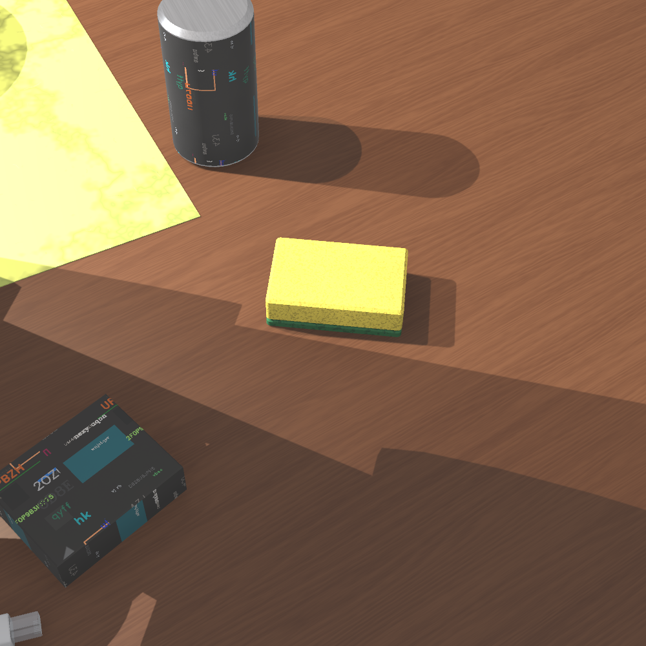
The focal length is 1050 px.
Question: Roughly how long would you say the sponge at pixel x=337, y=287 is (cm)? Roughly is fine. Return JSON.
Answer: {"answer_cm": 9}

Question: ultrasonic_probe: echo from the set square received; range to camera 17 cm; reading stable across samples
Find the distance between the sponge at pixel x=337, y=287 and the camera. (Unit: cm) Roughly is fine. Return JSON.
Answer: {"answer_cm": 69}

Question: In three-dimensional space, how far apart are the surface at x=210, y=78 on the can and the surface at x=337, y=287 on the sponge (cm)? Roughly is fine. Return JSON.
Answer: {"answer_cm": 17}

